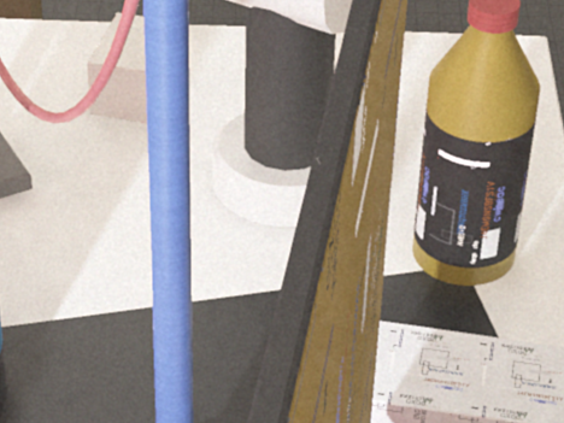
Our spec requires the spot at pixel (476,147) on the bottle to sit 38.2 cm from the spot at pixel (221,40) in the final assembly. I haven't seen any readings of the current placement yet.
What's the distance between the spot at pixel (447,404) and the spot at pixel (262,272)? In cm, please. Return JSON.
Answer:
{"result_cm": 22.9}
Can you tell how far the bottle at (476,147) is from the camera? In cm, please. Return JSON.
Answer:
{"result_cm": 102.9}
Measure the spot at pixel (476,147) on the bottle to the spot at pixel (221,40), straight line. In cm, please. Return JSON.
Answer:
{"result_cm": 34.4}
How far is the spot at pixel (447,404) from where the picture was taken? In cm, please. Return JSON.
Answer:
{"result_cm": 90.8}
